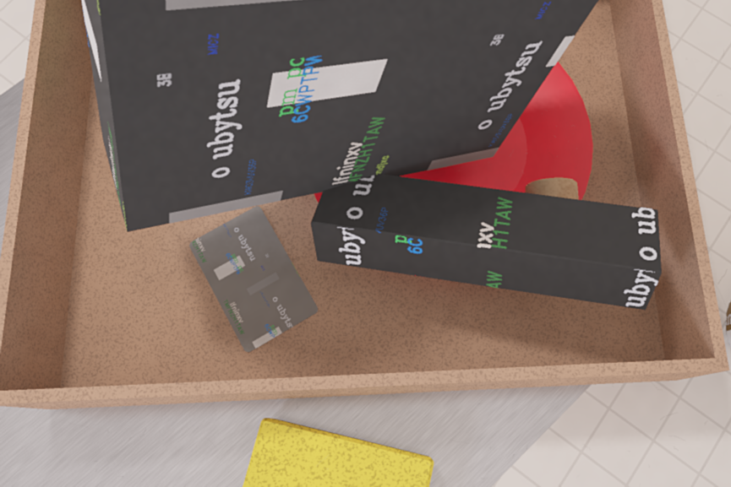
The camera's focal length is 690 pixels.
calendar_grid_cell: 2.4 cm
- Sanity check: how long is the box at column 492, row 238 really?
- 18.8 cm or so.
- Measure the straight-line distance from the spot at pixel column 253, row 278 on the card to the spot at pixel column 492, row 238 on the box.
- Looks like 17.3 cm.
